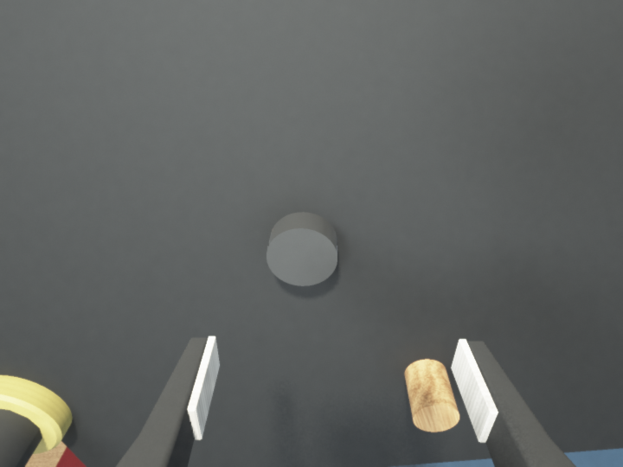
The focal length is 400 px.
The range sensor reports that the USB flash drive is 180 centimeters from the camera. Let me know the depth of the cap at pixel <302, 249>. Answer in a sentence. It's roughly 23.7 centimeters from the lens.
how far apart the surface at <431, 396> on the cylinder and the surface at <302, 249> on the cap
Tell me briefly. Approximately 14.8 centimeters.
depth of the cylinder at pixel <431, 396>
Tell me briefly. About 28.5 centimeters from the camera.
